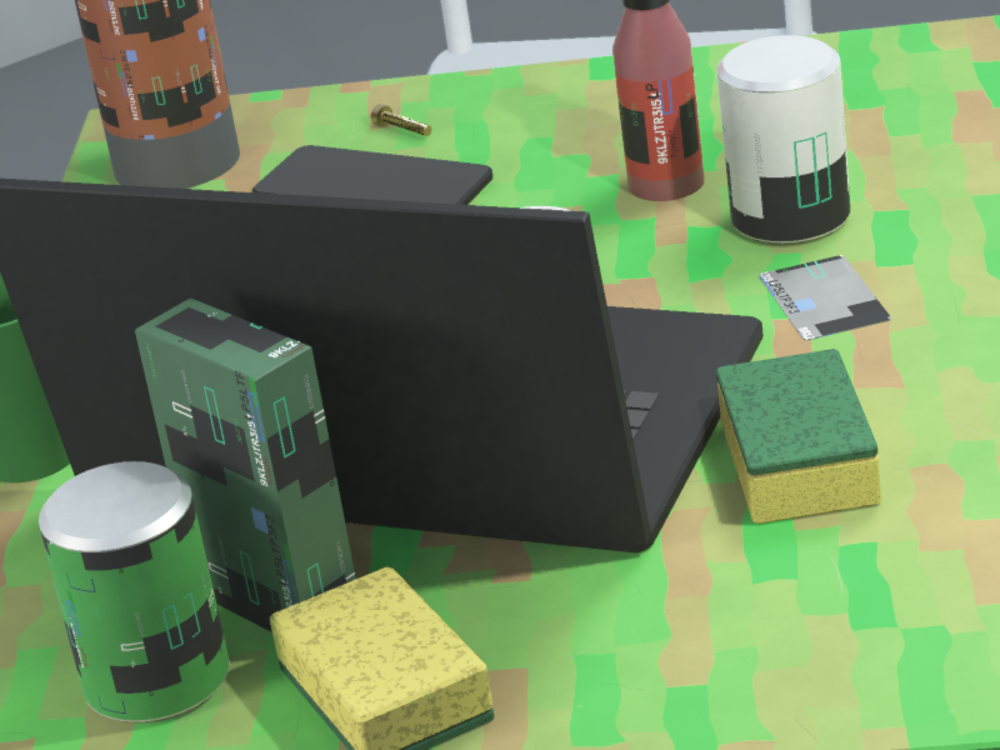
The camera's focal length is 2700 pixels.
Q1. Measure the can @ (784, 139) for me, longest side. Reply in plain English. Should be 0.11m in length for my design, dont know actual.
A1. It's about 0.13m long.

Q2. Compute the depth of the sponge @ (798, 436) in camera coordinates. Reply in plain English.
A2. Estimated at 1.4m.

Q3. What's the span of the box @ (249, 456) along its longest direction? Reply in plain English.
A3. That's around 0.15m.

